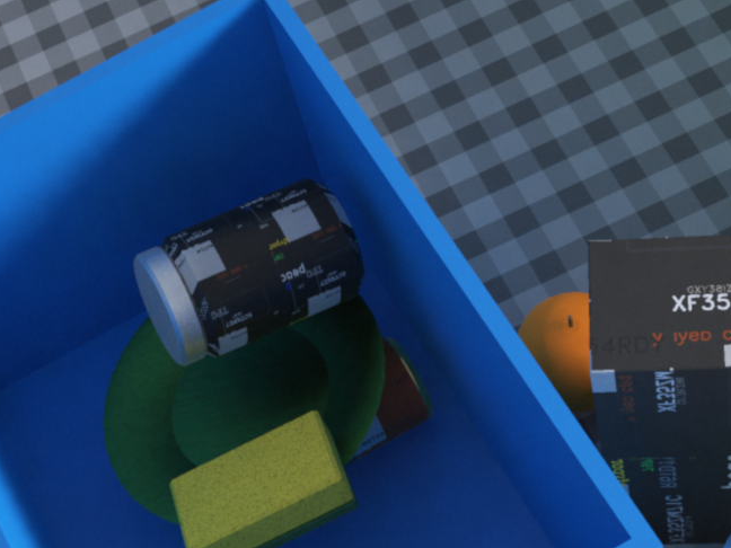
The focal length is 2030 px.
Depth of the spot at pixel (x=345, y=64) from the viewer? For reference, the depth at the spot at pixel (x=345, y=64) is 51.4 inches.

51.4 inches.

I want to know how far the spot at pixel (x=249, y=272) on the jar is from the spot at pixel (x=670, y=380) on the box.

Approx. 9.3 inches.

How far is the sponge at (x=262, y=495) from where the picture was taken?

Approx. 40.7 inches.

